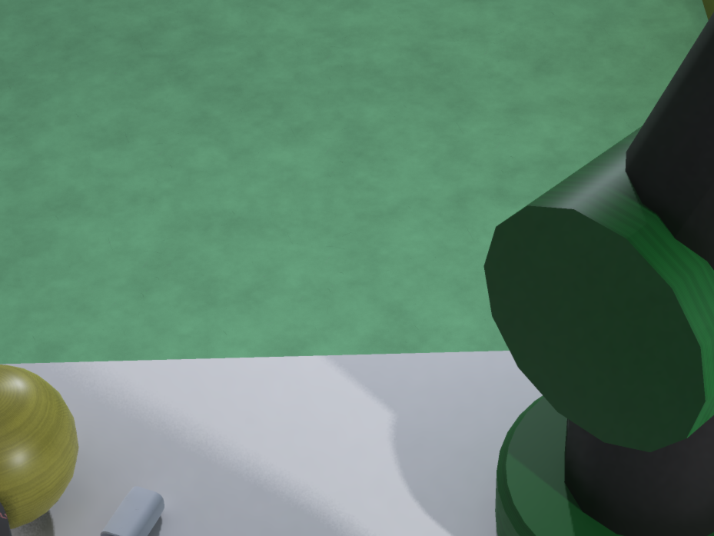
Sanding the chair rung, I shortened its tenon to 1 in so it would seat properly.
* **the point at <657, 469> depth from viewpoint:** 27.8 in
